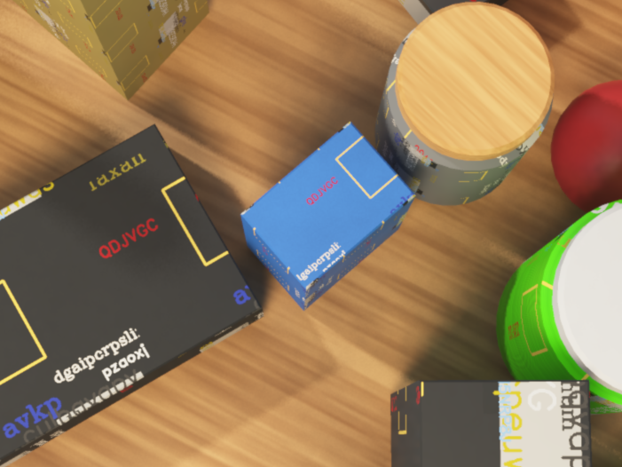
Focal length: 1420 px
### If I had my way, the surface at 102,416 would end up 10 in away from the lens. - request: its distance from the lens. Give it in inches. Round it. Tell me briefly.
Depth: 27 in.

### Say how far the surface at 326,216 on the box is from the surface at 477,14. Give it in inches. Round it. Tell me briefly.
Around 4 in, point to point.

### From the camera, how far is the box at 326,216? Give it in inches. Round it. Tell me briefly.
I'd estimate 23 in.

